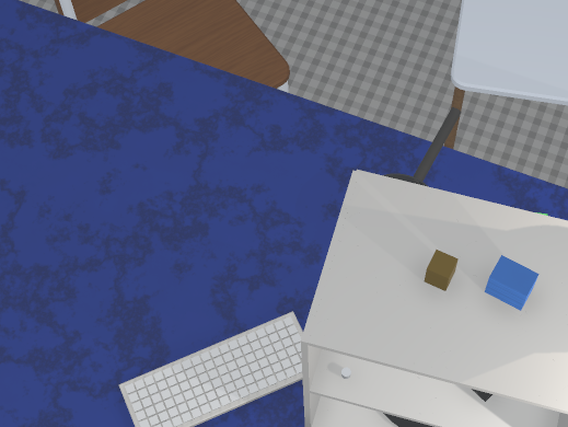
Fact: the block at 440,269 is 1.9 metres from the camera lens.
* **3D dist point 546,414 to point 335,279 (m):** 0.5
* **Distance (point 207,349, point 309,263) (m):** 0.3
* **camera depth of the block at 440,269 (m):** 1.9
